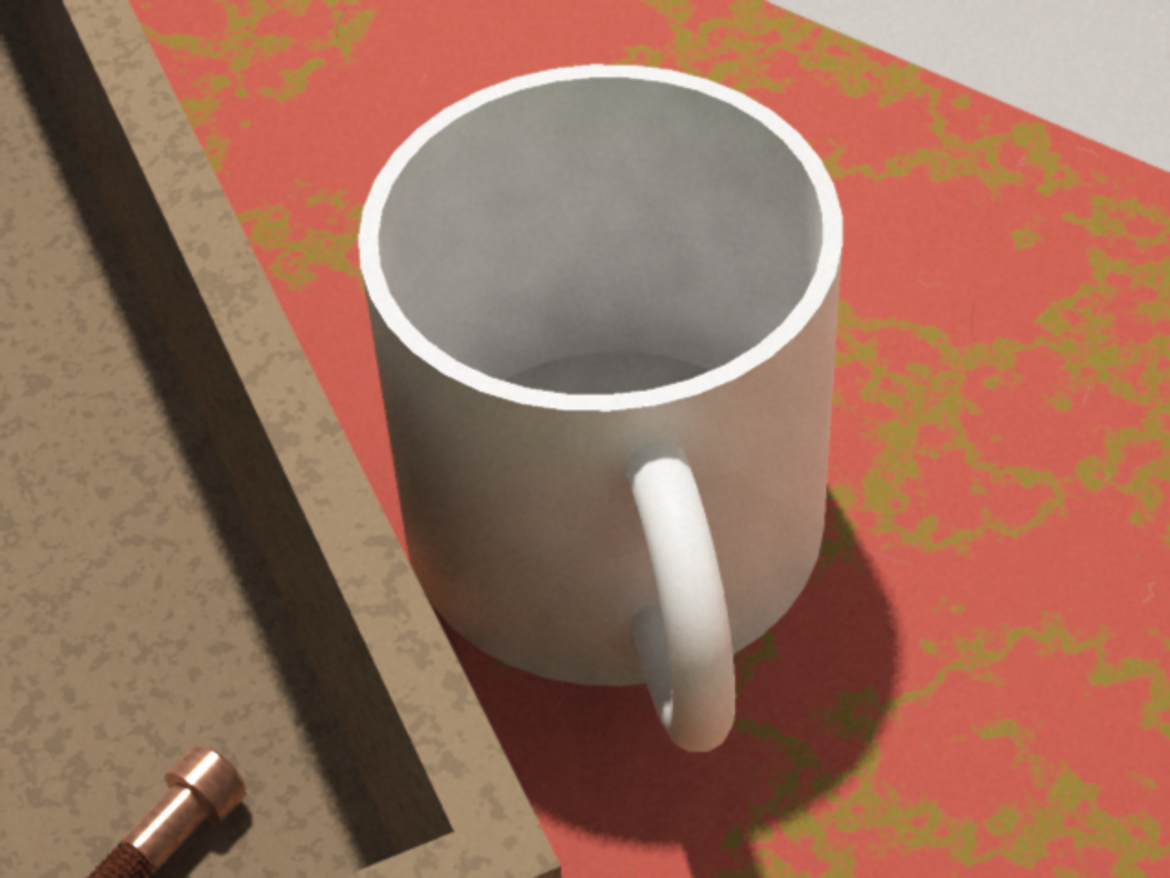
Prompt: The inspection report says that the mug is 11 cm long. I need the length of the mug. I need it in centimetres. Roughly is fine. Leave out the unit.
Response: 11

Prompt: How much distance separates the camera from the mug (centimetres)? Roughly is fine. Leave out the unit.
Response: 46

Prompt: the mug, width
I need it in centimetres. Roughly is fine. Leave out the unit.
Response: 8

